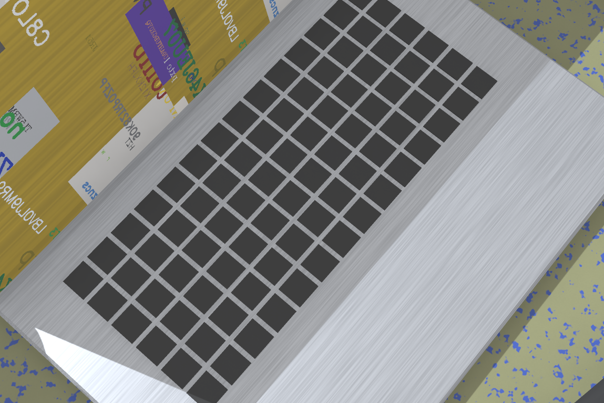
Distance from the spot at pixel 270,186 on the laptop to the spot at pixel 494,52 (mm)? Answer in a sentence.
The distance from the spot at pixel 270,186 on the laptop to the spot at pixel 494,52 is 165 mm.
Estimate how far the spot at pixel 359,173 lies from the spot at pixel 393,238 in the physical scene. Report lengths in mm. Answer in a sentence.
The 3D distance between the spot at pixel 393,238 and the spot at pixel 359,173 comes to 44 mm.
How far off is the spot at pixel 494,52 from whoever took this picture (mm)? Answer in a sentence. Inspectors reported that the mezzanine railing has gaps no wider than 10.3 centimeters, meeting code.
The range from the camera to the spot at pixel 494,52 is 546 mm.
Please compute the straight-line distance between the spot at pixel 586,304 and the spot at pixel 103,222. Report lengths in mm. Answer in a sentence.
A string stretched from the spot at pixel 586,304 to the spot at pixel 103,222 would measure 284 mm.
